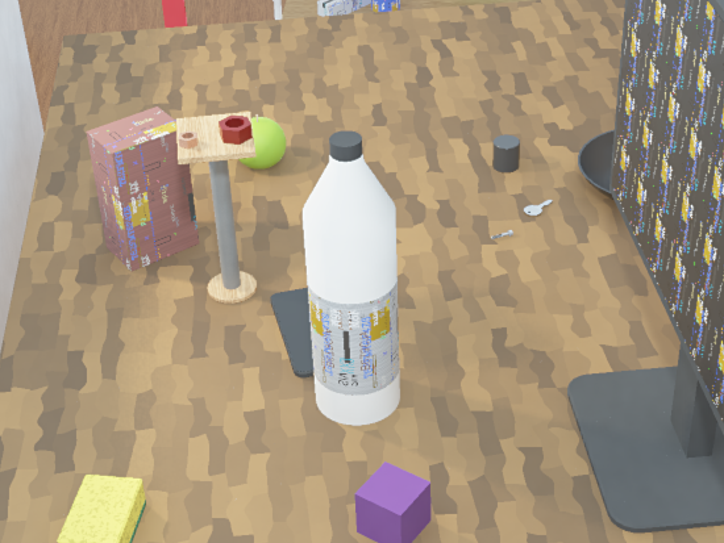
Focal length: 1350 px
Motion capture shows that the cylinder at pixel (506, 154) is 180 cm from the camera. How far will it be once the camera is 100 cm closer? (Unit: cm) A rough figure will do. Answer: 80 cm
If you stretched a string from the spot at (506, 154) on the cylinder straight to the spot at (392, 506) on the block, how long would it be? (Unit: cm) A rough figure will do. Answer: 68 cm
